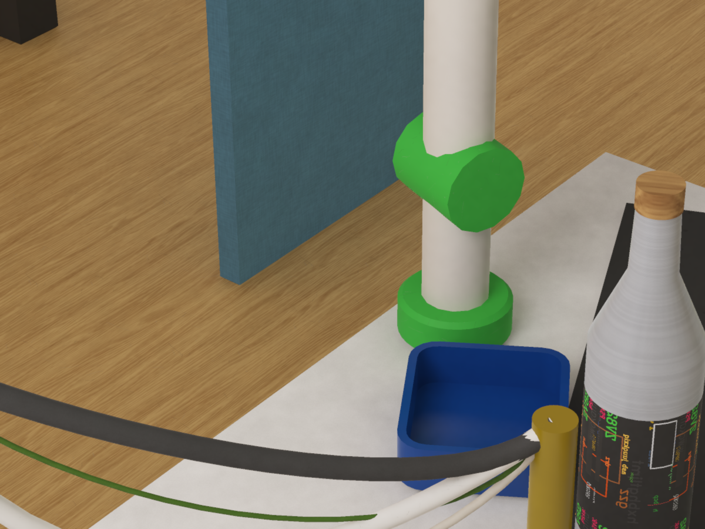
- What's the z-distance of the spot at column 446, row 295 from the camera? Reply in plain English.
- The spot at column 446, row 295 sits about 1.59 metres away.
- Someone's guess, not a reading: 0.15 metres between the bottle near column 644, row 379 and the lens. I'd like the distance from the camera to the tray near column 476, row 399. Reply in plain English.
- Approximately 1.55 metres.
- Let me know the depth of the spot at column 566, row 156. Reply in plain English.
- 3.7 metres from the camera.
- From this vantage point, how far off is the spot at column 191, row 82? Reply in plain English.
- The camera is 3.95 metres from the spot at column 191, row 82.
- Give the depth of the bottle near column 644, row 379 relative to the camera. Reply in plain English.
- Its depth is about 1.27 metres.
